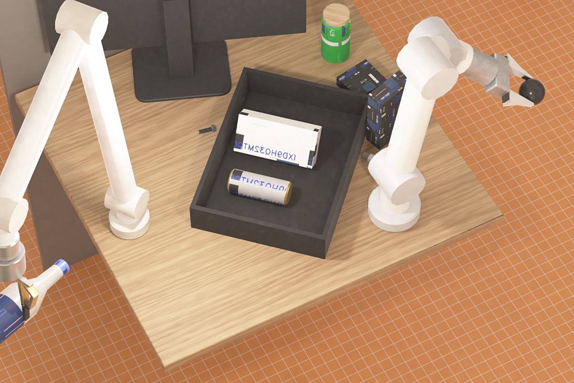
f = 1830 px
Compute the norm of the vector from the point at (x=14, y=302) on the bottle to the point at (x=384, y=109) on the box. 0.96 m
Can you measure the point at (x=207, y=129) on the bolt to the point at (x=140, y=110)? 0.17 m
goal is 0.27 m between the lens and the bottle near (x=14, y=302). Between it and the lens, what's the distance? 3.47 m
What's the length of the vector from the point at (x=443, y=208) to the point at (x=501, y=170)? 1.07 m
